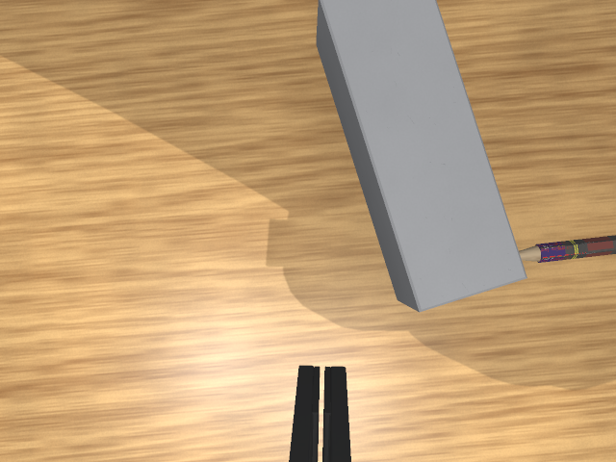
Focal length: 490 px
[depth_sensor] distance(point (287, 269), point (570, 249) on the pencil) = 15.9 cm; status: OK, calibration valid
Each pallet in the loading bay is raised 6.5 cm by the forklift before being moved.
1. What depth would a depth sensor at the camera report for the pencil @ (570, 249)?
roughly 27.2 cm
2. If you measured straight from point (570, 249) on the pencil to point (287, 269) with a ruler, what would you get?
15.9 cm
